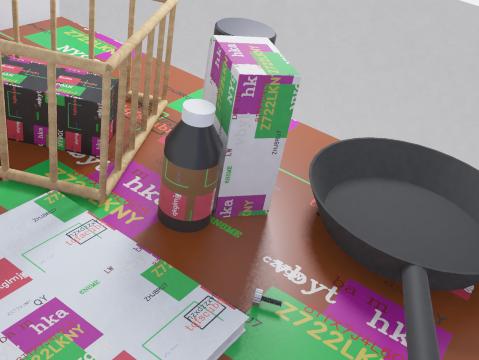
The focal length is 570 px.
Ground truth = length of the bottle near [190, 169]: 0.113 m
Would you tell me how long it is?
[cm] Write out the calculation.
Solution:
Physical size = 11.3 cm, as given
No estimate is needed, so the answer is 11.3 cm.
